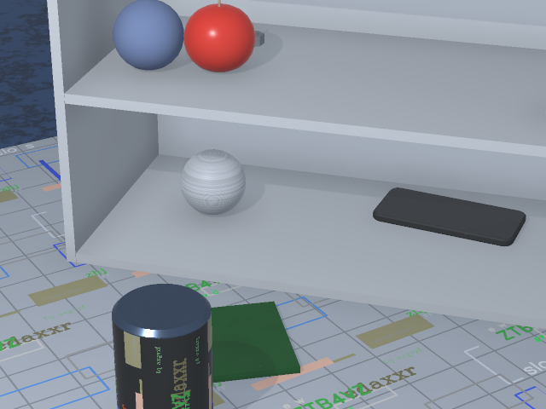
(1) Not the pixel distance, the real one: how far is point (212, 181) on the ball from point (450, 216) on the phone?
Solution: The distance from point (212, 181) on the ball to point (450, 216) on the phone is 0.243 meters.
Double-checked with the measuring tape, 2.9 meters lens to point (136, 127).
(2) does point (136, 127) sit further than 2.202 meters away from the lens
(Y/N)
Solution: Y.
